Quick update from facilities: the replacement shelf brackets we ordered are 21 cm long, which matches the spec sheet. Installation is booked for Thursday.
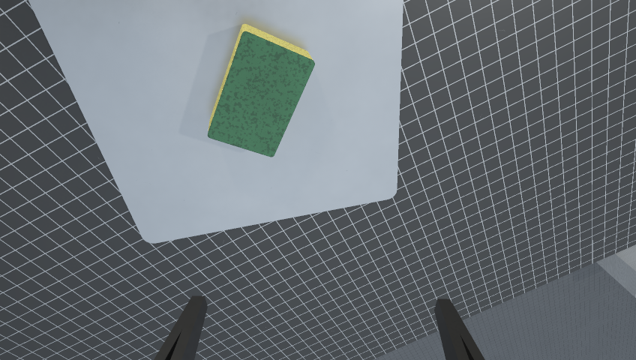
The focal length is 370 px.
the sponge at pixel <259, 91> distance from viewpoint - 36 cm
